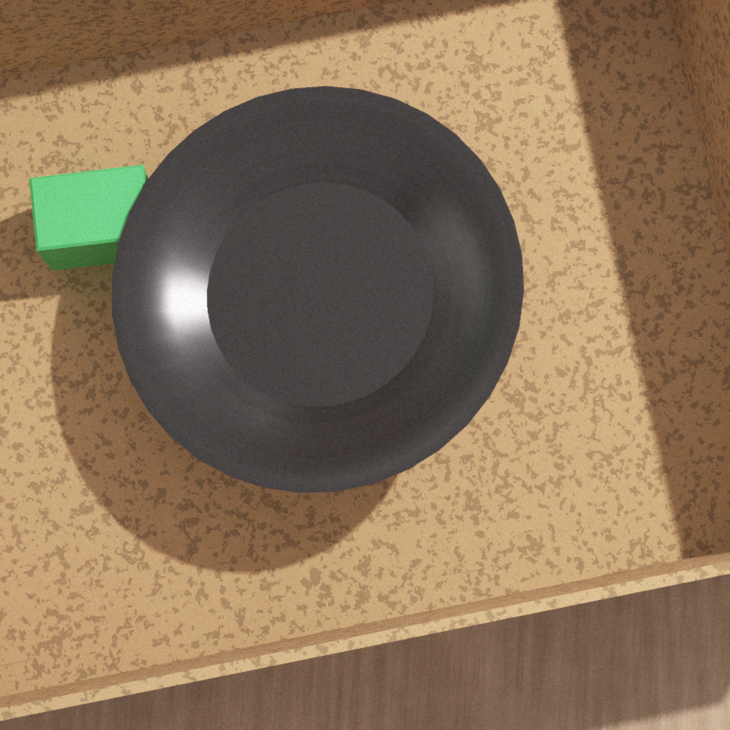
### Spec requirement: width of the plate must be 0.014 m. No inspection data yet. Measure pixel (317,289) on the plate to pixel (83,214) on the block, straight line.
0.096 m

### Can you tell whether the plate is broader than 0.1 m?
yes

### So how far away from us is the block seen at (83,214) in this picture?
0.652 m

